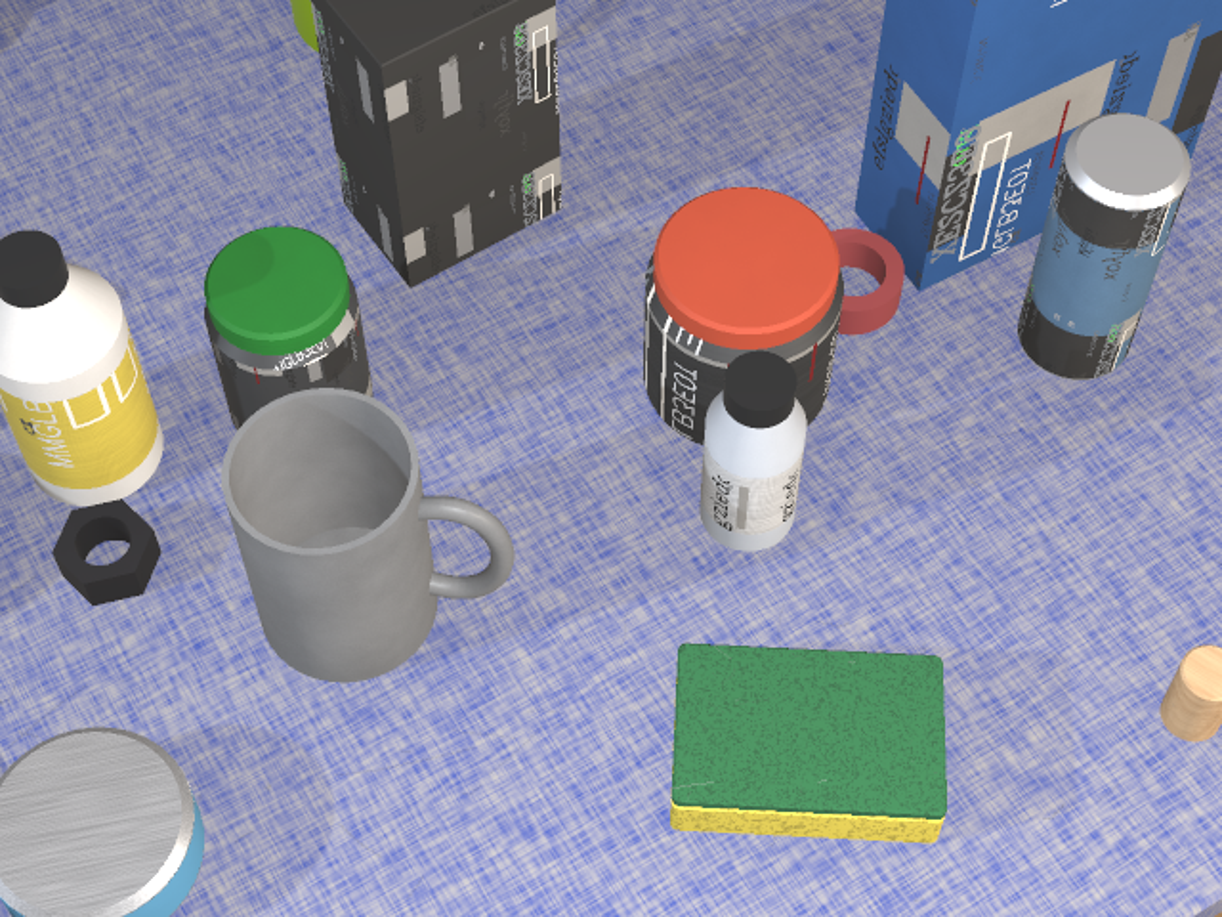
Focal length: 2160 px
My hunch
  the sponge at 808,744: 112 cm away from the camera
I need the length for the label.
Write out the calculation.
Distance from the camera: about 87.6 cm
Opposite edges: (675, 736), (944, 749)
Apparent size = sqrt((944 - 675)^2 + (749 - 736)^2) = 269 px
Actual size = distance from the camera * apparent size / focal length = 87.6 * 269 / 2160 = 10.9 cm
